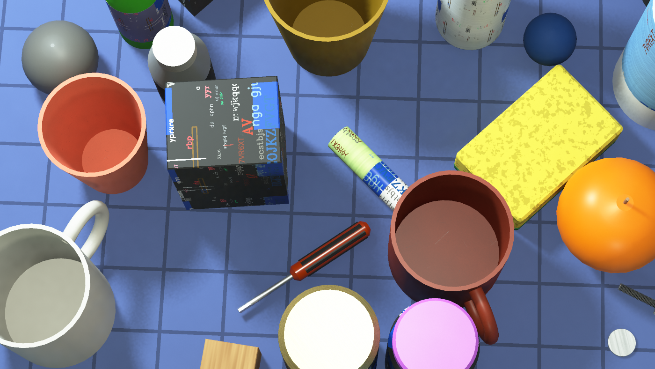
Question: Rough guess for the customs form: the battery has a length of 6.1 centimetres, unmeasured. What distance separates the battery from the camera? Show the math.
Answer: True size ≈ 6.7 cm
Opposite edges: (336, 134), (399, 197)
Apparent size = √((399 - 336)² + (197 - 134)²) = 89 px
Focal length ≈ 1430 px
Depth = focal length · true size / apparent size = 1430 · 6.7 / 89 = 107.7 cm
